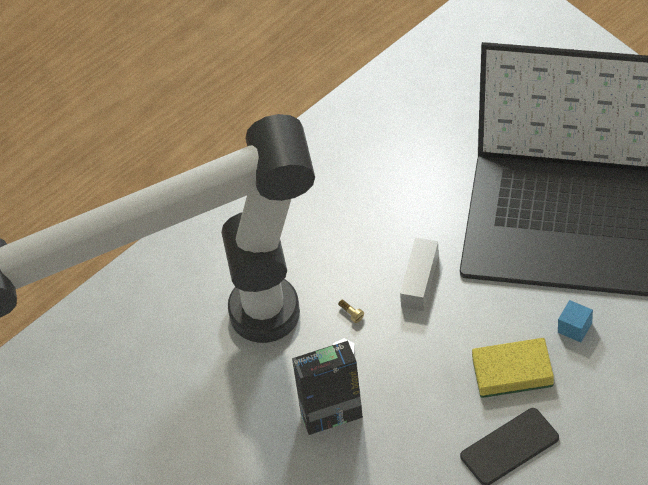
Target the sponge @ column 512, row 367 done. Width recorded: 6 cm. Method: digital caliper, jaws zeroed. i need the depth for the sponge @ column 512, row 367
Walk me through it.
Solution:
Actual span = 6.0 cm (as stated)
Opposite edges: (509, 343), (516, 392)
Span in pixels = sqrt((516 - 509)^2 + (392 - 343)^2) = 49 px
Focal length ≈ 2390 px
Depth = focal length * actual span / span in pixels = 2390 * 6.0 / 49 = 292.7 cm
